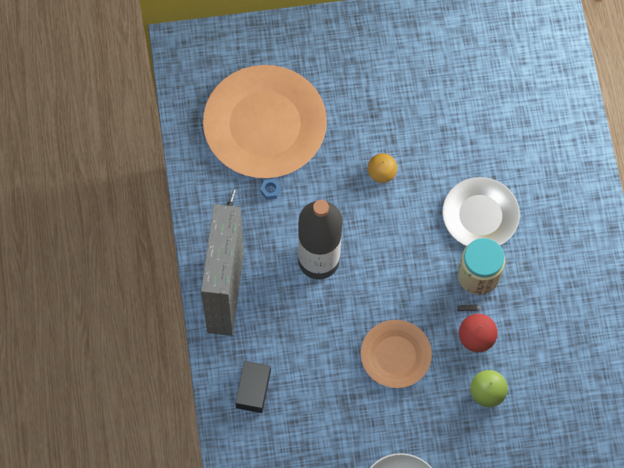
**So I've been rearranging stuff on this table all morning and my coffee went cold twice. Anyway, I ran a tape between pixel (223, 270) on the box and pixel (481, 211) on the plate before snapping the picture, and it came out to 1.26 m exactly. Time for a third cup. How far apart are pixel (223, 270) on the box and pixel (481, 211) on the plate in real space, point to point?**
Taking depth into account, pixel (223, 270) on the box and pixel (481, 211) on the plate are 1.26 m apart.

